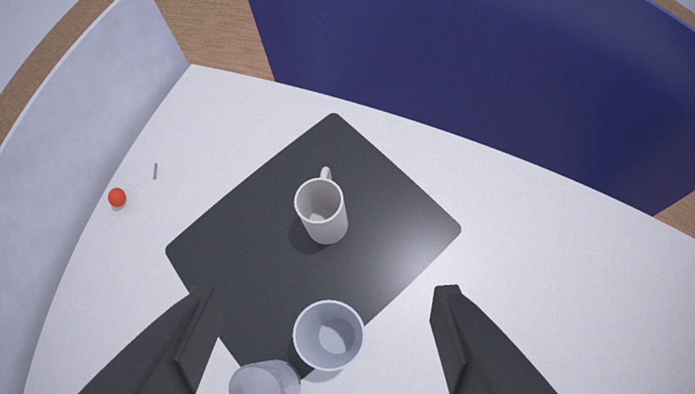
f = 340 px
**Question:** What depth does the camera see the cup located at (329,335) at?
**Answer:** Approximately 19 in

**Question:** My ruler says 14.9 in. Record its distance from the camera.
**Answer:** 14.9 in

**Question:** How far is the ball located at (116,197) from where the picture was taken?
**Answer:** Approximately 17.5 in

